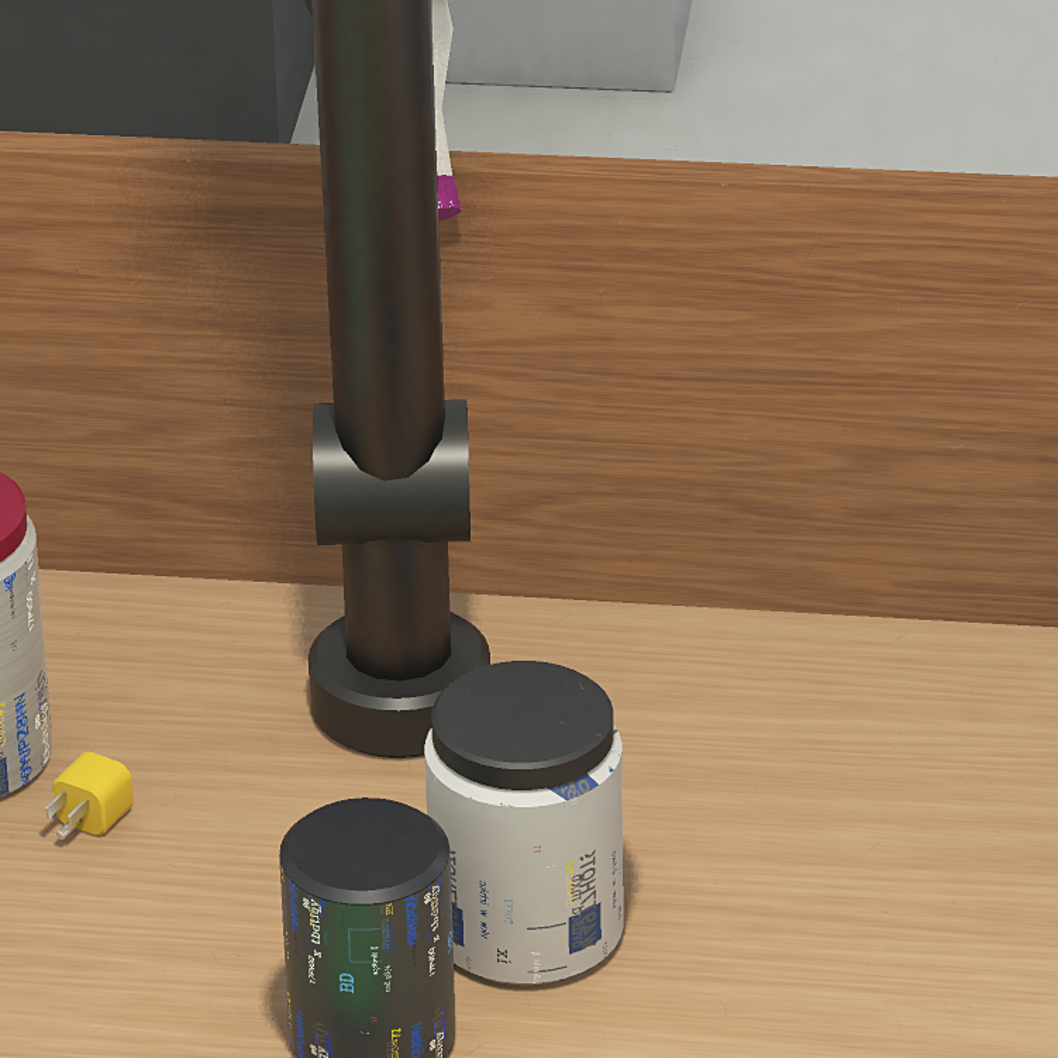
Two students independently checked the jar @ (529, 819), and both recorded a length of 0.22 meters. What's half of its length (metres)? 0.11 meters.
